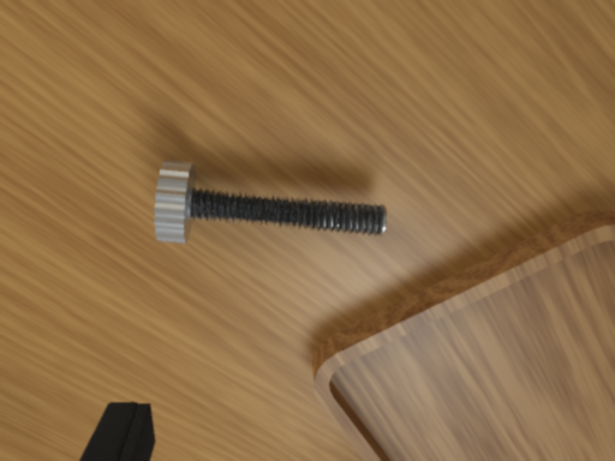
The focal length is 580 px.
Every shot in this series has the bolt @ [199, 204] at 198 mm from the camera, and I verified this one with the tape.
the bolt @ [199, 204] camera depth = 198 mm.
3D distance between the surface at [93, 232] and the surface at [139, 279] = 26 mm.
